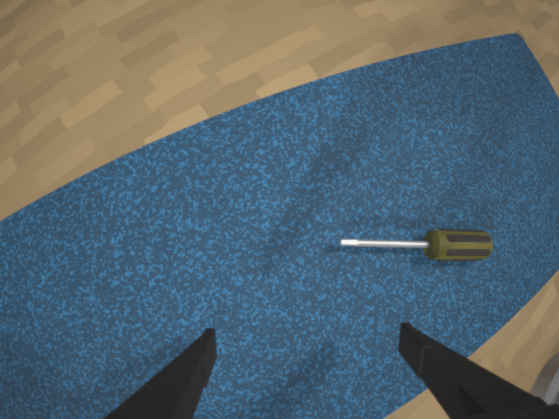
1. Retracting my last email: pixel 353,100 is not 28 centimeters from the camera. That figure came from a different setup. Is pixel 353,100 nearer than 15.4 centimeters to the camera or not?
nope
